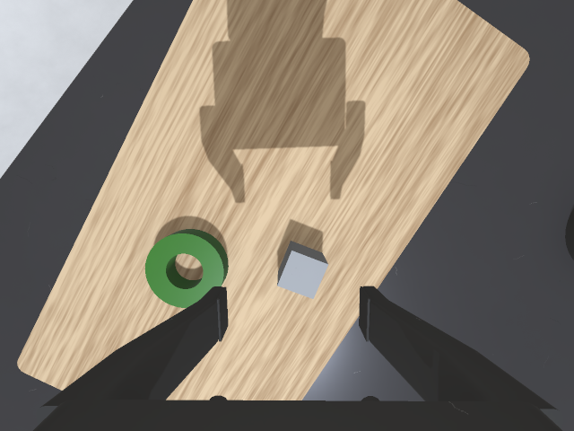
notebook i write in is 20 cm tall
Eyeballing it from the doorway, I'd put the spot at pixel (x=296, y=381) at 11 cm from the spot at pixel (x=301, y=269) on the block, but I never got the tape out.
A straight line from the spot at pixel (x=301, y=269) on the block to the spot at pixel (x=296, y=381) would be 13.5 cm long.
